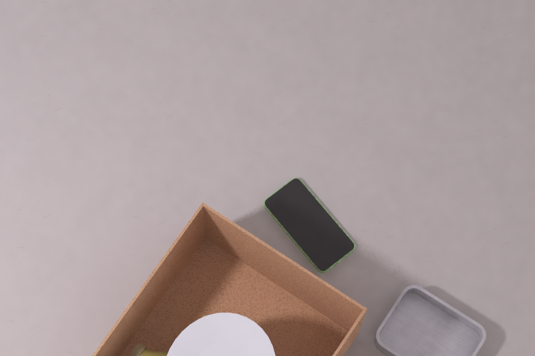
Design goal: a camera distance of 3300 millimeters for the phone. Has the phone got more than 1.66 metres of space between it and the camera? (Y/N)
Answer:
Y
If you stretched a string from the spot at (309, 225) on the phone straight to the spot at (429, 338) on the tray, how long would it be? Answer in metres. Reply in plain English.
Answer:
Close to 0.27 metres.
